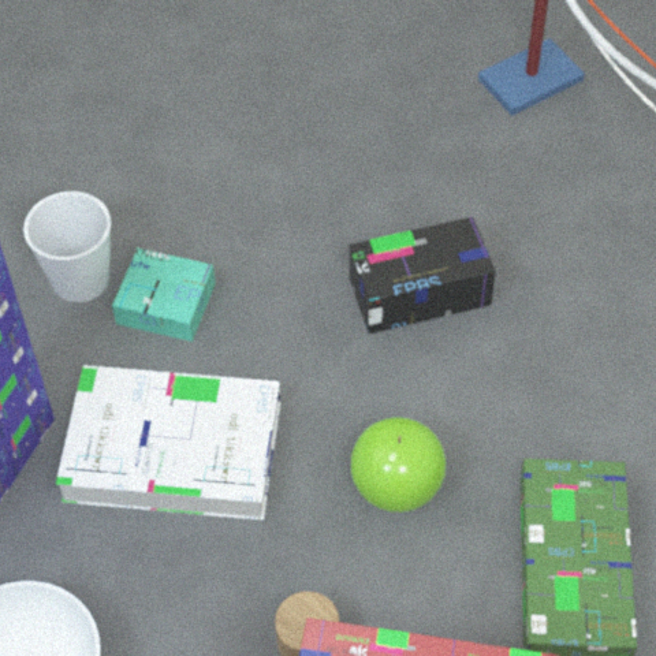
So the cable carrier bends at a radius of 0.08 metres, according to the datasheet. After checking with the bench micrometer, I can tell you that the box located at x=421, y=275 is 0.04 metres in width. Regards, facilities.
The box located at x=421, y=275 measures 0.04 metres across.
